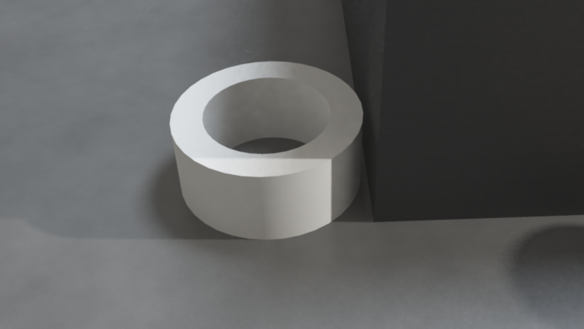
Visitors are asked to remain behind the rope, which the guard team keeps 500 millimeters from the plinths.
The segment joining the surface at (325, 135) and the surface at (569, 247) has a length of 150 millimeters.
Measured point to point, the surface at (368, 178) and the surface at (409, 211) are 38 millimeters apart.
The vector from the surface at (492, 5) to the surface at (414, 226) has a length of 140 millimeters.
